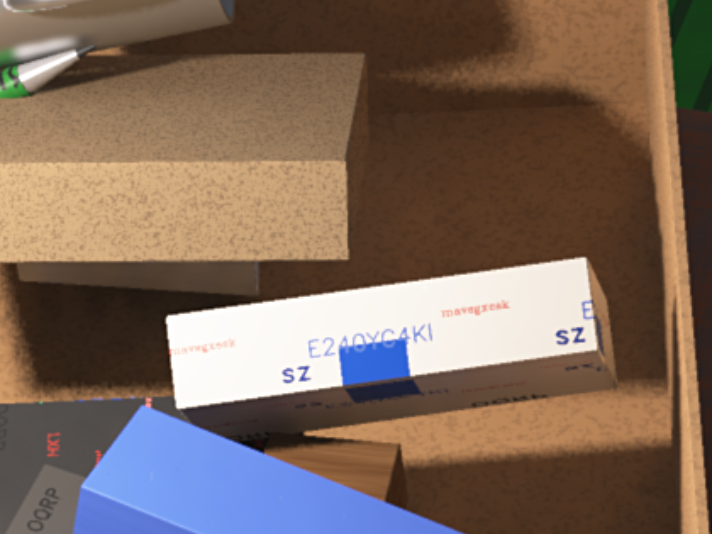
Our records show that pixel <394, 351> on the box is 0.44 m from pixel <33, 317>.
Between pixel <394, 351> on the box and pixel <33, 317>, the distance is 0.44 m.
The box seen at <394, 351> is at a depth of 3.59 m.
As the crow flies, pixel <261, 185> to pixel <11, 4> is 0.19 m.
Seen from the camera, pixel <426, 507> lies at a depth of 3.84 m.
